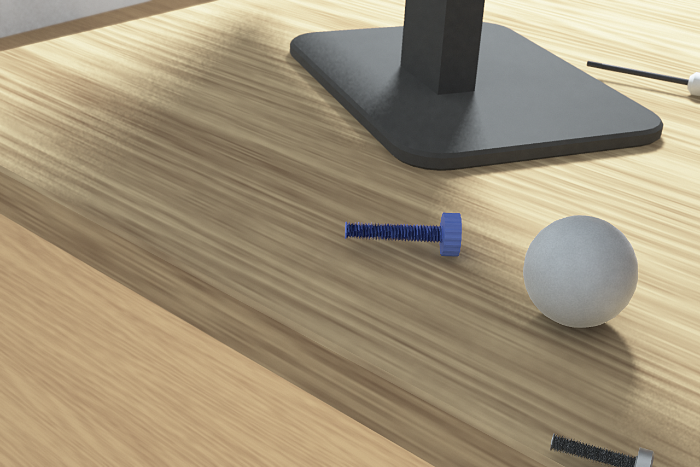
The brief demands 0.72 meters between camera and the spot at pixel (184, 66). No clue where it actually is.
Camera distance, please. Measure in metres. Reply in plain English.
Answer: Estimated at 0.642 meters.
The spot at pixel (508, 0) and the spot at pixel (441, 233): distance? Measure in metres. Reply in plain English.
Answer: Just about 0.45 meters.
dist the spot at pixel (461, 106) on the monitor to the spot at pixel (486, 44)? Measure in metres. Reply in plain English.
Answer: 0.128 meters or so.
